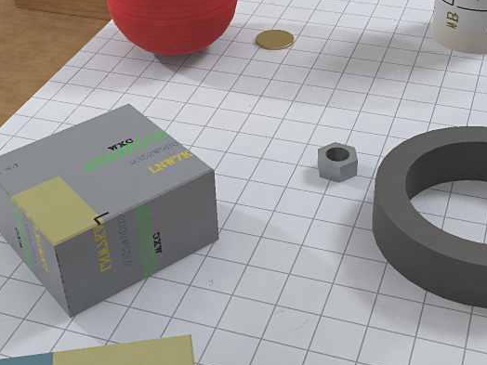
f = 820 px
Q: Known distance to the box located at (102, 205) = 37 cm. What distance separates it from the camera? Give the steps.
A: Depth ≈ 37.0 cm (as stated)
No estimate is needed, so the answer is 37.0 cm.
